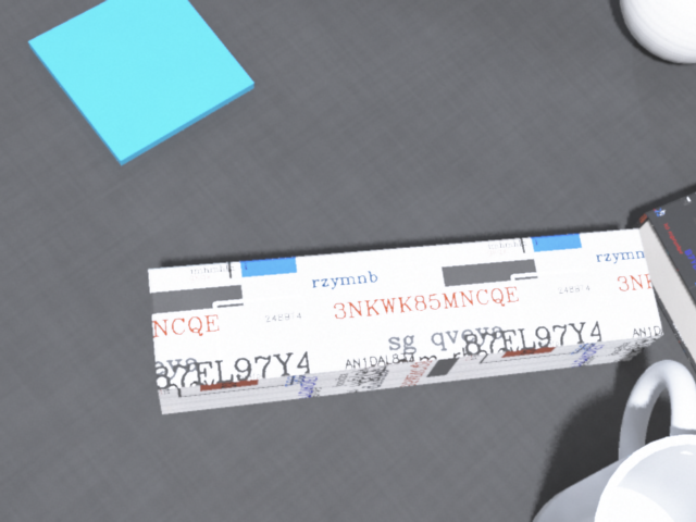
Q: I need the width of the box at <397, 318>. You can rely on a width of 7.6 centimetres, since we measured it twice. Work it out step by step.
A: Real size = 7.6 cm, as given
So the width is 7.6 cm.
